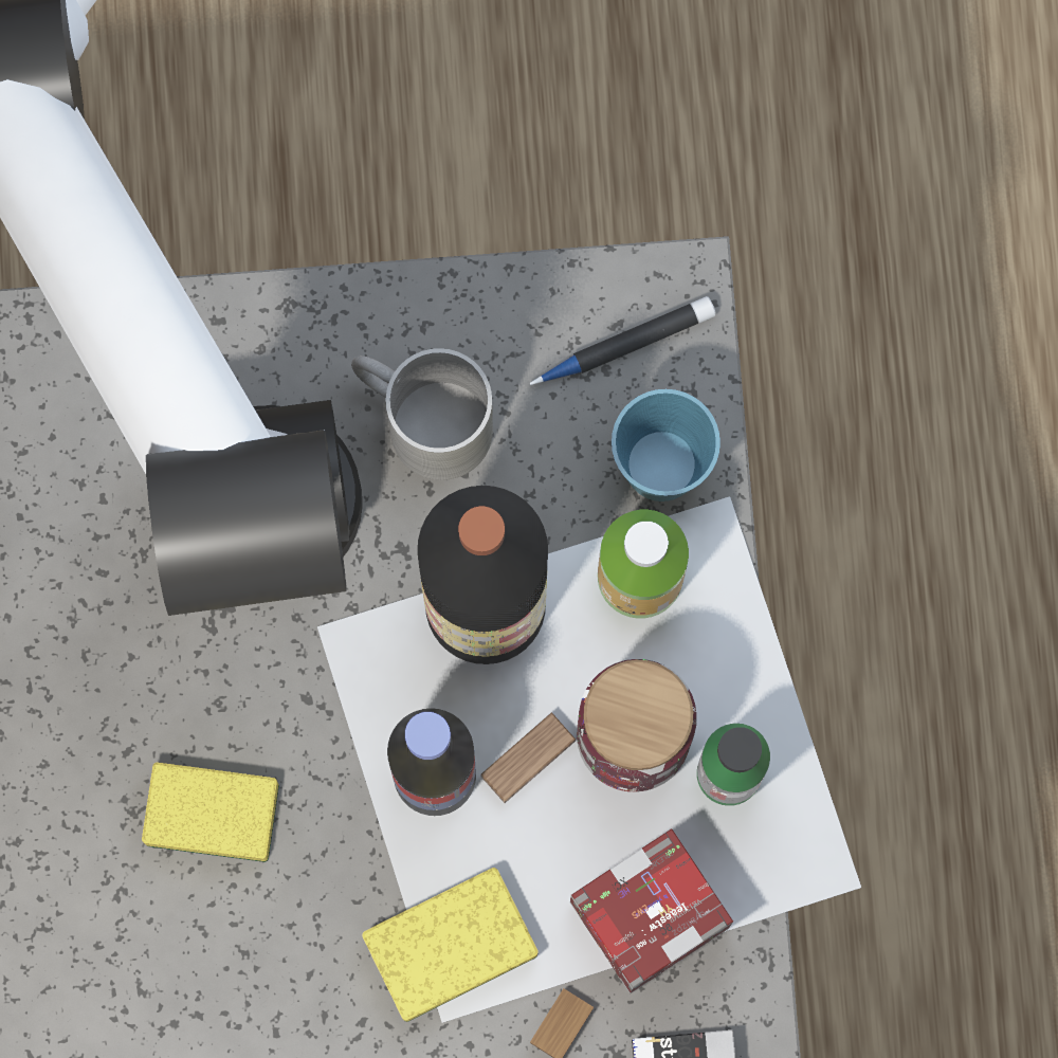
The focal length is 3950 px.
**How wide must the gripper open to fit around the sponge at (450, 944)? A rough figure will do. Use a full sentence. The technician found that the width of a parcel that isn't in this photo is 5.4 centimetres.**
Width-wise, the sponge at (450, 944) comes in at 7 centimetres.

